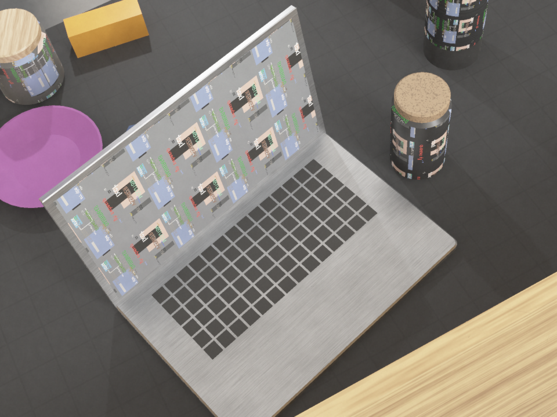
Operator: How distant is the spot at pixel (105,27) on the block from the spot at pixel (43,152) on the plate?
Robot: A straight line from the spot at pixel (43,152) on the plate to the spot at pixel (105,27) on the block would be 19.5 cm long.
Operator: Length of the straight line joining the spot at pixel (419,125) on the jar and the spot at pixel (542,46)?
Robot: Measured point to point, the spot at pixel (419,125) on the jar and the spot at pixel (542,46) are 29.5 cm apart.
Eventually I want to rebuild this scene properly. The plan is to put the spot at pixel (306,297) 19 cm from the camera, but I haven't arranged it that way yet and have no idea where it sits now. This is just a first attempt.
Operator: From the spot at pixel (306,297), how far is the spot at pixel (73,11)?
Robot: Measured point to point, the spot at pixel (306,297) and the spot at pixel (73,11) are 142.4 cm apart.
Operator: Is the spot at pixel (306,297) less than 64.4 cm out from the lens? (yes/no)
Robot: No
